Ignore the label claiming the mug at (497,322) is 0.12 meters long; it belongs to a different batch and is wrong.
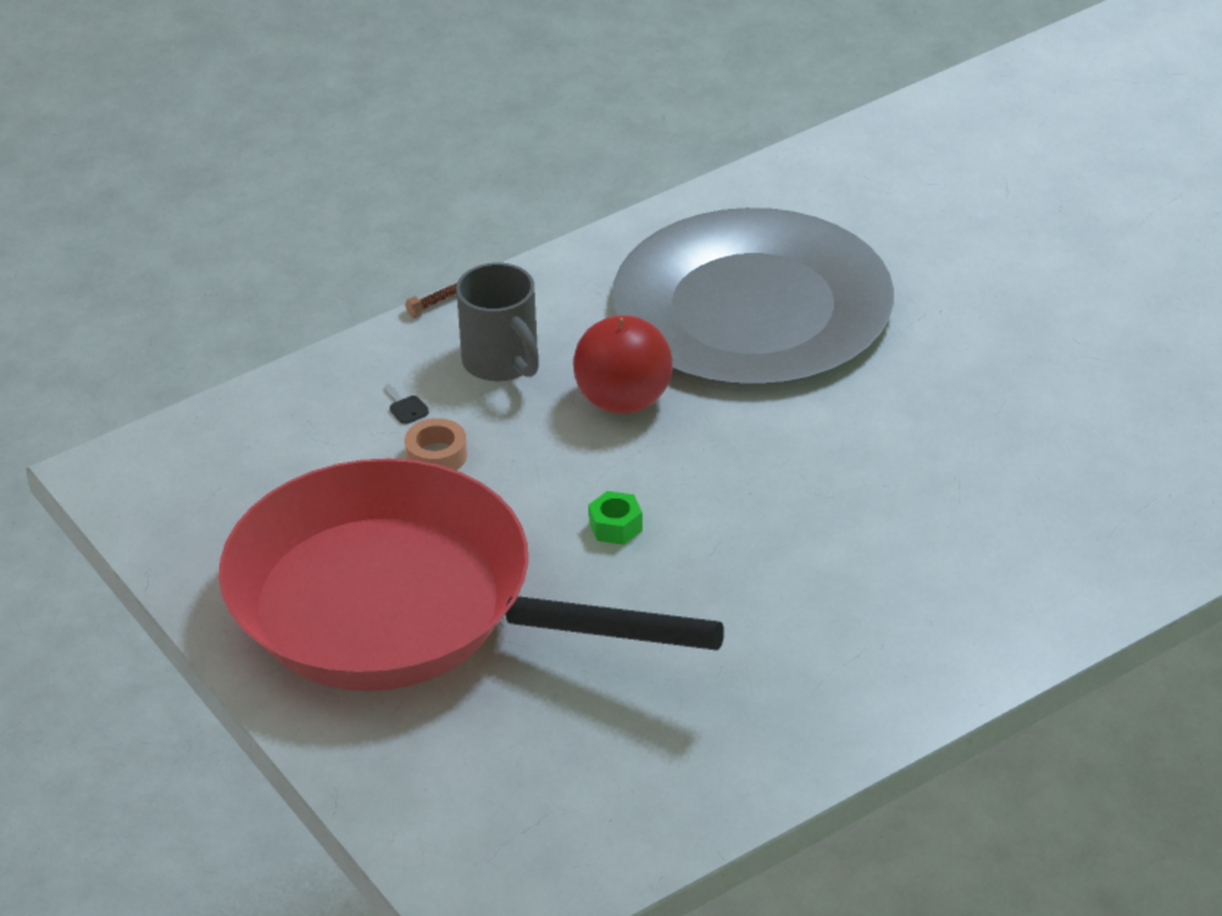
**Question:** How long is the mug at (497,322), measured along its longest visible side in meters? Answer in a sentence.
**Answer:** The true length of the mug at (497,322), not its pixel size, is 0.1 meters.

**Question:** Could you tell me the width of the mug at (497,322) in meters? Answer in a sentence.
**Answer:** Width-wise, the mug at (497,322) comes in at 0.06 meters.

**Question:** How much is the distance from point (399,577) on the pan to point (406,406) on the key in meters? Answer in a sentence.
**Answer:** The Euclidean distance from point (399,577) on the pan to point (406,406) on the key measures 0.21 meters.

